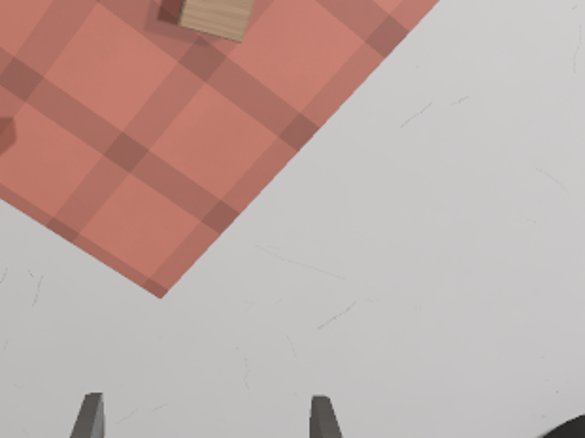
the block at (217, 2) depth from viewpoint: 10 inches
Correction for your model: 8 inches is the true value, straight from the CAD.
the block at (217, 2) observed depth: 8 inches
